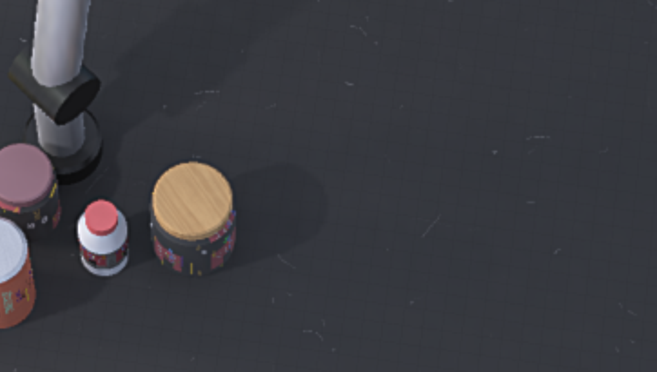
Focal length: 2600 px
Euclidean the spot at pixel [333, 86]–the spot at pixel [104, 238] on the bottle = 0.3 m.
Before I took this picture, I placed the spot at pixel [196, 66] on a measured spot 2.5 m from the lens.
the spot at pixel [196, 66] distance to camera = 2.5 m.
